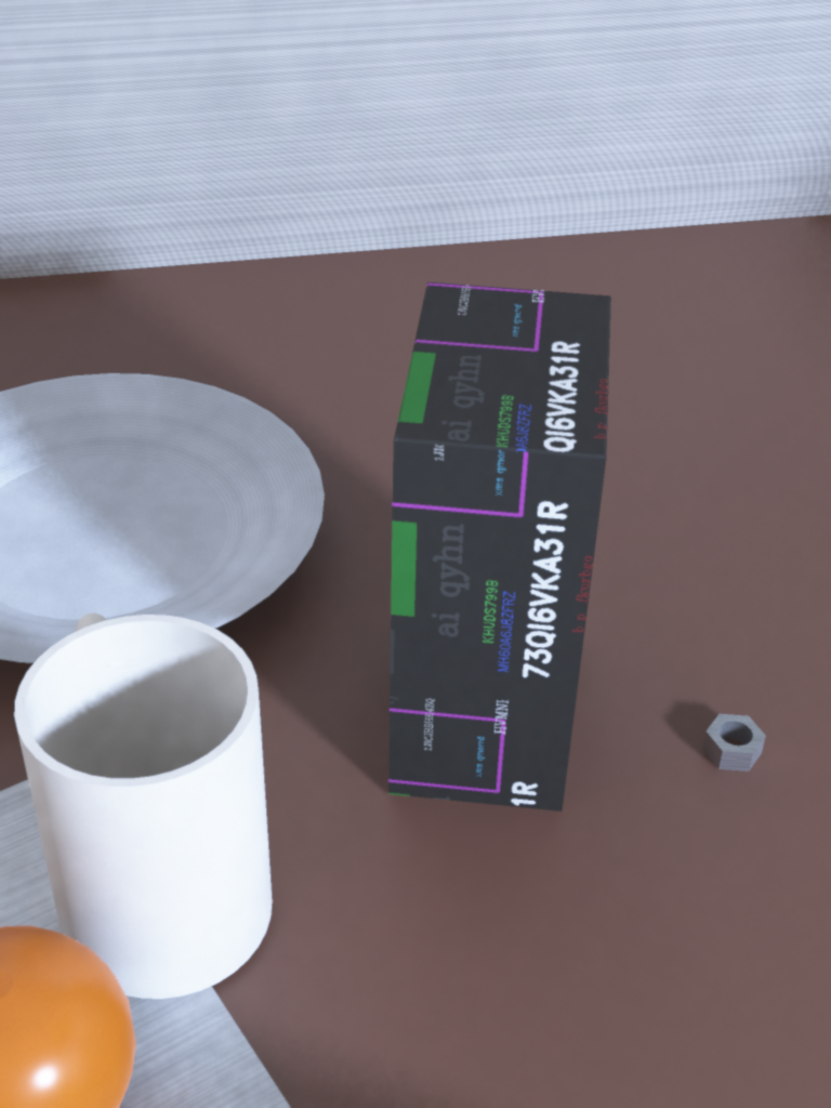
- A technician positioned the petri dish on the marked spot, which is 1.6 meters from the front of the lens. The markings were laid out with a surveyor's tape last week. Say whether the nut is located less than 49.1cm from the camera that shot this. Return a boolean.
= false
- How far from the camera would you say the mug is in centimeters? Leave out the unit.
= 43.7
